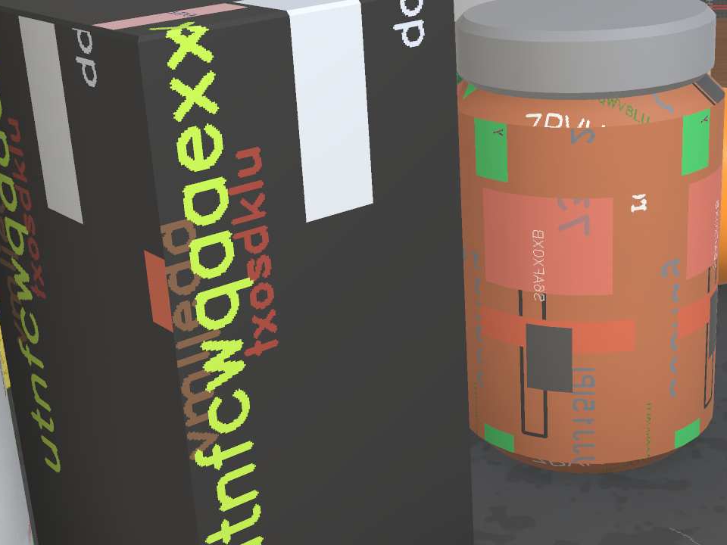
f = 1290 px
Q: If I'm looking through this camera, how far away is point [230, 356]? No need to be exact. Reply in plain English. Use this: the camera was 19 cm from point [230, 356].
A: That's 19 cm.
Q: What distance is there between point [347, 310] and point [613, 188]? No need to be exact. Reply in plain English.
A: Straight line: 7 cm.
